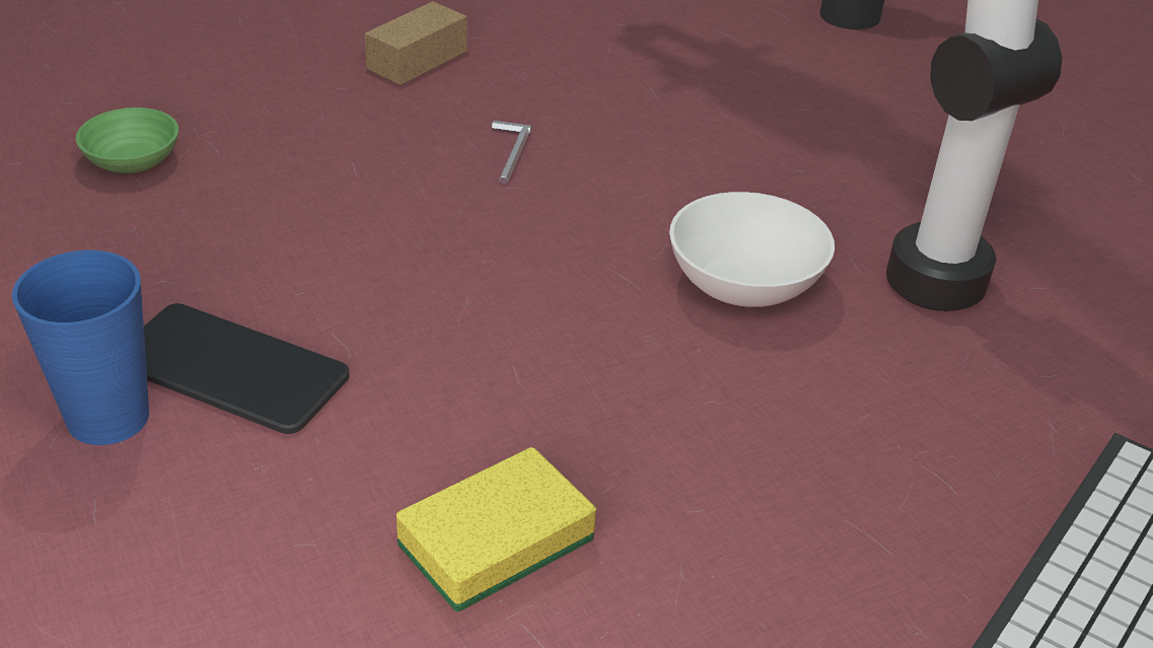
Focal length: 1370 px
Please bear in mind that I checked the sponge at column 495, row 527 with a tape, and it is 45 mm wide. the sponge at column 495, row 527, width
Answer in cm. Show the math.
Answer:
Real size = 4.5 cm (given)
So the width is 4.5 cm.
